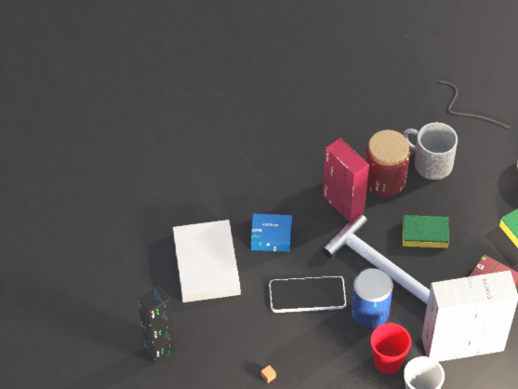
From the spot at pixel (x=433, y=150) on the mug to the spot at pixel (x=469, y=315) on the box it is 0.5 metres.
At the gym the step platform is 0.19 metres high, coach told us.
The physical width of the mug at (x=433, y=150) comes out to 0.1 metres.
